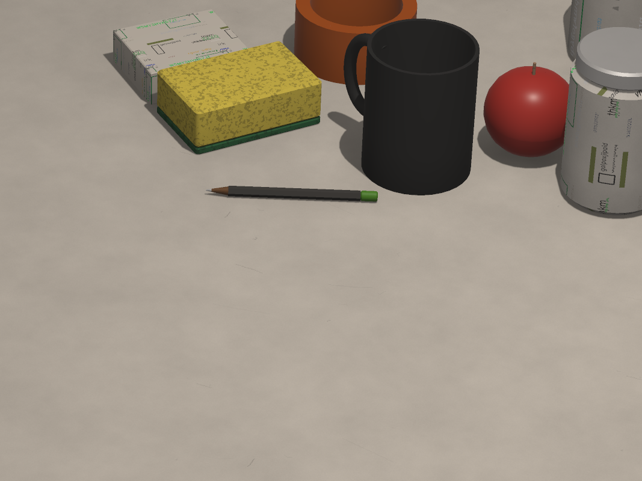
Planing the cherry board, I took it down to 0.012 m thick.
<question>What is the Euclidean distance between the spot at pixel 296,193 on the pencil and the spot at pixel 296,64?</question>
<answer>~0.14 m</answer>
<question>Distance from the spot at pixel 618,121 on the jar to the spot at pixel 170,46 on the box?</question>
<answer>That's roughly 0.39 m.</answer>
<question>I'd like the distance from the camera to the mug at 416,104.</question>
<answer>It's 2.25 m away.</answer>
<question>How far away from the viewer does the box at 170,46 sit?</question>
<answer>I'd say 2.41 m.</answer>
